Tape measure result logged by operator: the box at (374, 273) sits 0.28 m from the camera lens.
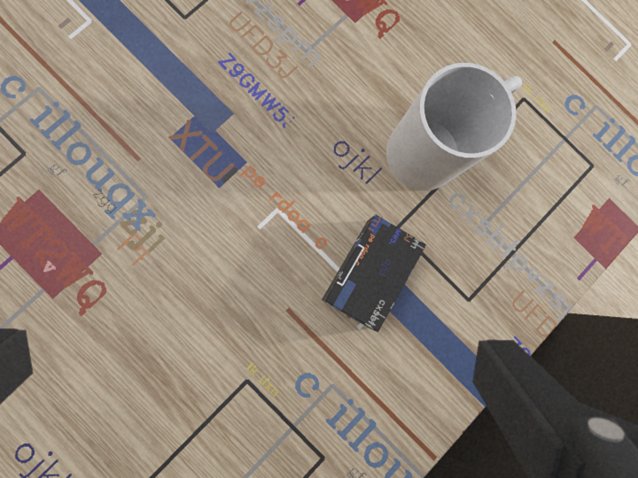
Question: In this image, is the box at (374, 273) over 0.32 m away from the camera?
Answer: No

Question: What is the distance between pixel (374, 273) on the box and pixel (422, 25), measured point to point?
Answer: 0.19 m

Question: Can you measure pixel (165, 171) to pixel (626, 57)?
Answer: 0.36 m

